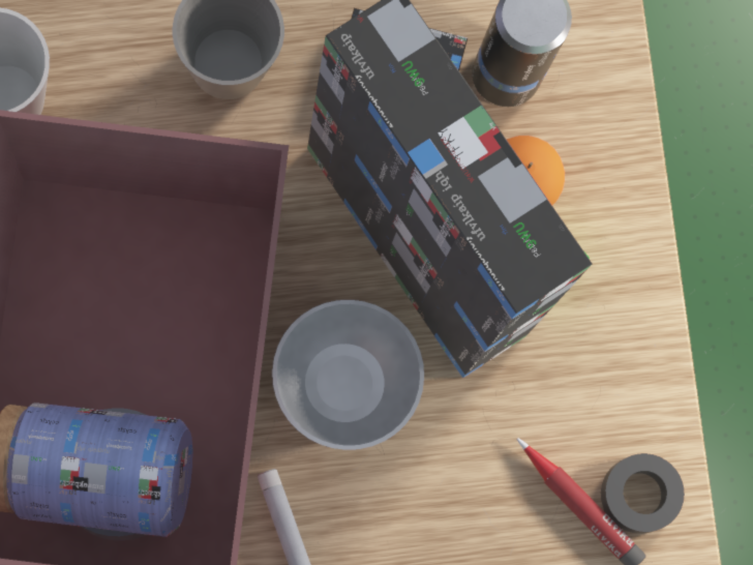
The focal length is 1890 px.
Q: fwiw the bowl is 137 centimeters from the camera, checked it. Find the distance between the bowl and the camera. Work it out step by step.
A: Depth = 137.0 cm (as stated)
So the depth is 137.0 cm.
